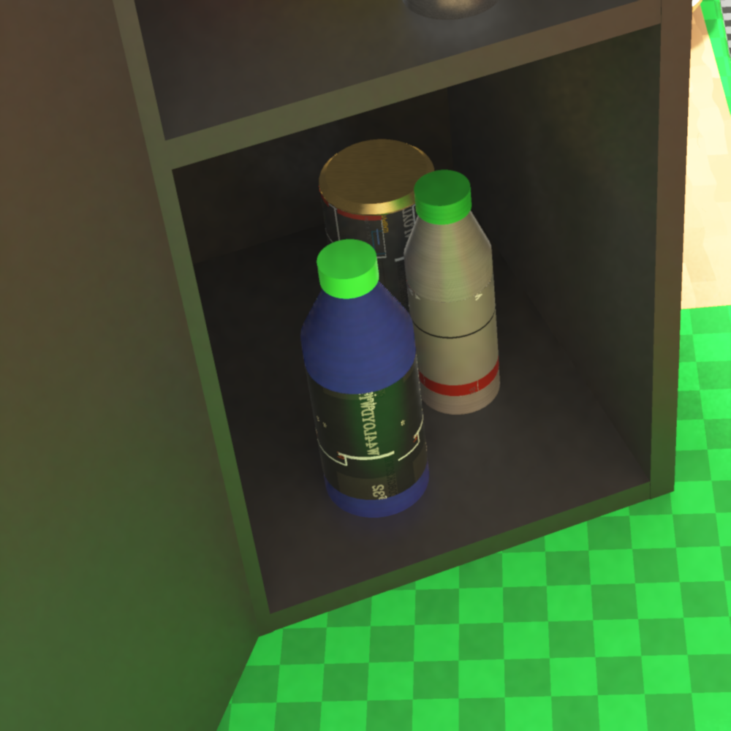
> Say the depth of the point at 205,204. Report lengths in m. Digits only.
1.127
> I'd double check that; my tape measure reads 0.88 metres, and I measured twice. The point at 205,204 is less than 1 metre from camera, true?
yes
